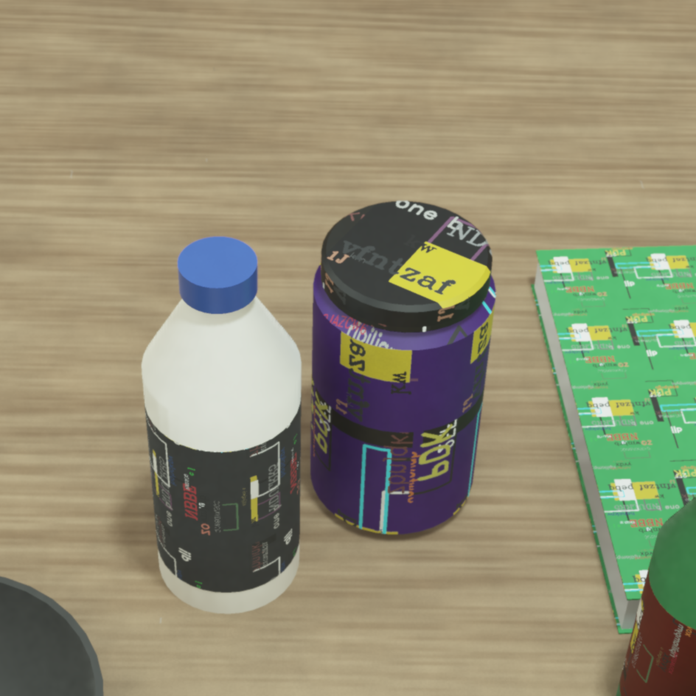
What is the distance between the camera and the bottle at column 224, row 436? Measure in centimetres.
60.3 cm.
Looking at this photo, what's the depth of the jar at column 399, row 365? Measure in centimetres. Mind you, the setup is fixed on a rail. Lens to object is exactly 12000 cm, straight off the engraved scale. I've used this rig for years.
I think there's been a mix-up: it looks like 63.4 cm, not 12000 cm.
